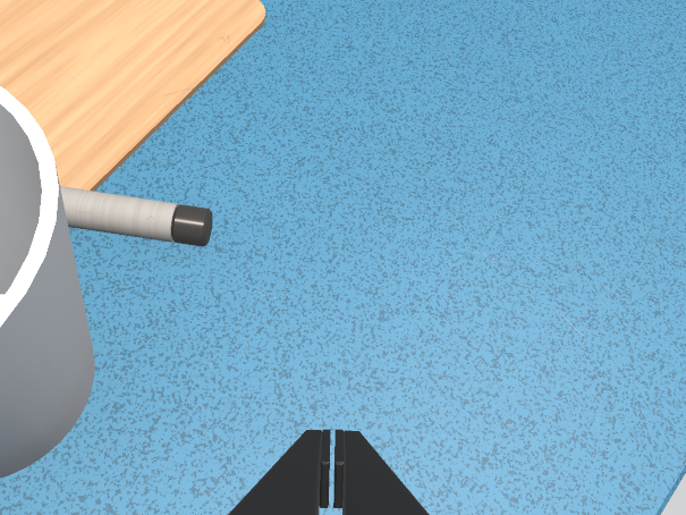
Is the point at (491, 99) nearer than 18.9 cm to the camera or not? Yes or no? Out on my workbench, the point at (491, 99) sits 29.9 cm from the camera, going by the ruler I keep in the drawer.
No
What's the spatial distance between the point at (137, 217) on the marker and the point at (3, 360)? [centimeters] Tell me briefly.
It comes to 10.8 cm.
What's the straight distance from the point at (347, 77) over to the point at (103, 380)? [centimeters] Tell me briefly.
I get 17.8 cm.
